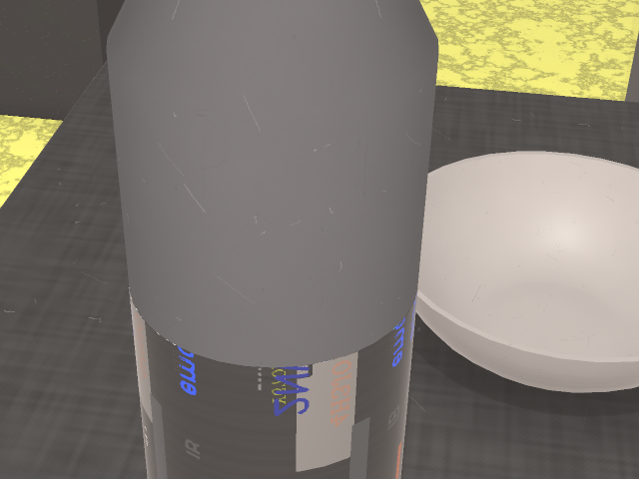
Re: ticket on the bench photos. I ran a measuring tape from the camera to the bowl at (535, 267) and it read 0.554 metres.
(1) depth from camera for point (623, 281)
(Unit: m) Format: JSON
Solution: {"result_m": 0.541}
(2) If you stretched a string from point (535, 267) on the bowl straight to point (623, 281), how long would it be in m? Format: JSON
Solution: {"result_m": 0.043}
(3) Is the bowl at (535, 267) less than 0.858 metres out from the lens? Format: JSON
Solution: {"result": true}
